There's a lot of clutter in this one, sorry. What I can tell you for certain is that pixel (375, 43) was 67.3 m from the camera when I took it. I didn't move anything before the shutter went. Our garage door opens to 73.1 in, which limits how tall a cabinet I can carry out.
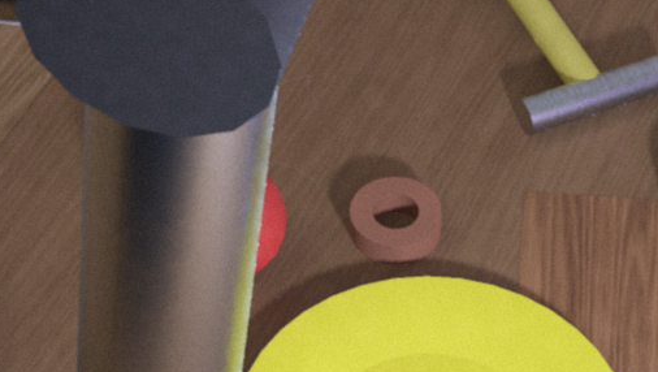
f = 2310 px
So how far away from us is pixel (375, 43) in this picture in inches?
Roughly 67.3 in. The 67.3 m figure must have the wrong number or unit.

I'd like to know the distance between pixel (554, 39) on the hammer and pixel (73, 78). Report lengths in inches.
31.6 in

